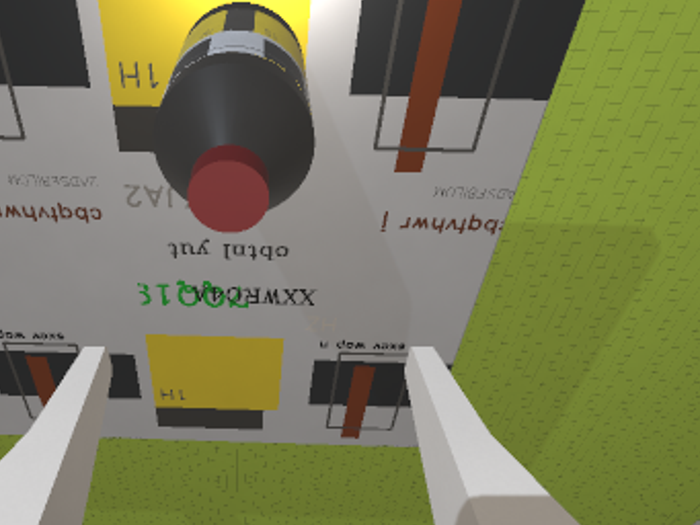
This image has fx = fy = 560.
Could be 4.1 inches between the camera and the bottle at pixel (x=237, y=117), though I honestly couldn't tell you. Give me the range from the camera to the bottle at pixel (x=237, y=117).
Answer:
8.4 inches
